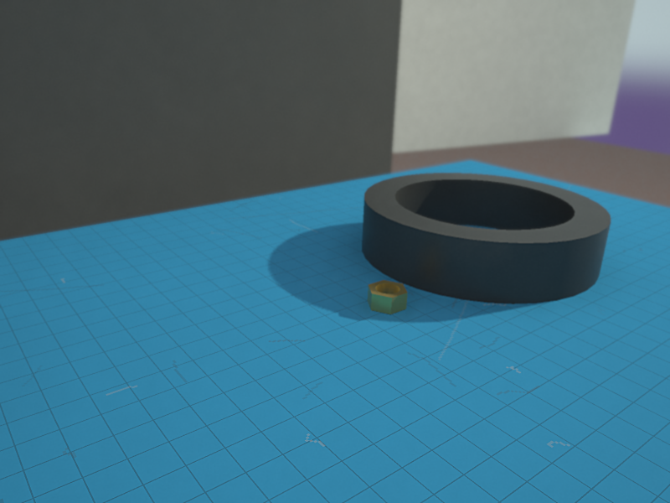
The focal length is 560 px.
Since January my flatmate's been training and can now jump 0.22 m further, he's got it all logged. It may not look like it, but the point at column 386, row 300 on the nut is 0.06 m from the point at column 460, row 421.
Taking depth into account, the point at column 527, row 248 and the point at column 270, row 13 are 0.29 m apart.
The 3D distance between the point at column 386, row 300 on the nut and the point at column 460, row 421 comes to 0.06 m.
